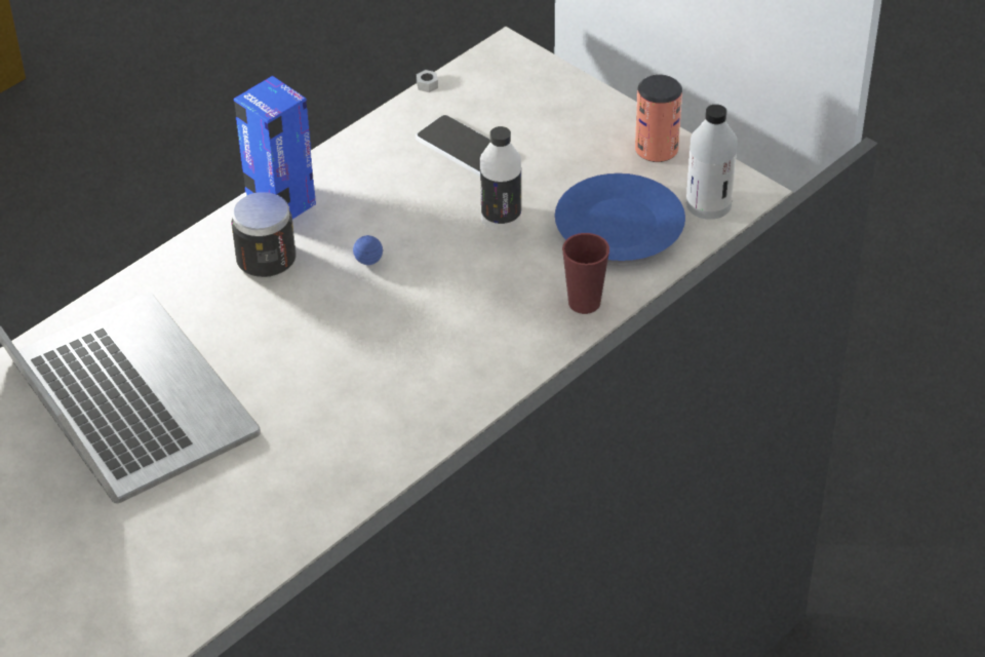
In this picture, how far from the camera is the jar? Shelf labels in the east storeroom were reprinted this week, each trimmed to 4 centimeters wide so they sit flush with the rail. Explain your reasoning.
True span ≈ 11.9 cm
Edge pixels: (258, 193), (268, 277)
Apparent span = √((268 − 258)² + (277 − 193)²) = 85 px
Focal length ≈ 2100 px
Distance from the camera = focal length × true span ÷ apparent span = 2100 × 11.9 ÷ 85 = 294.0 cm
